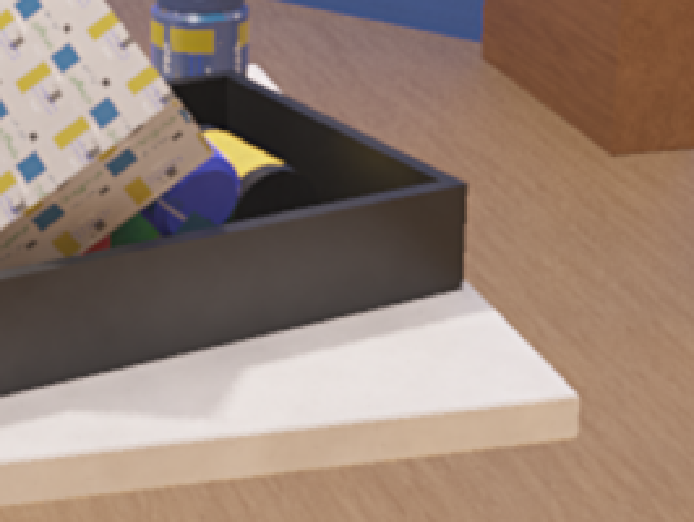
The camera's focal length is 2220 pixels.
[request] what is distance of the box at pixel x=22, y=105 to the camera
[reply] 1.34 metres
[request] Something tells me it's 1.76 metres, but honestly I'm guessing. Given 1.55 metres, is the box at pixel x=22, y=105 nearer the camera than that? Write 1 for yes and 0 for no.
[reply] 1
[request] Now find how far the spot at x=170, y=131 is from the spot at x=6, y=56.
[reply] 0.12 metres
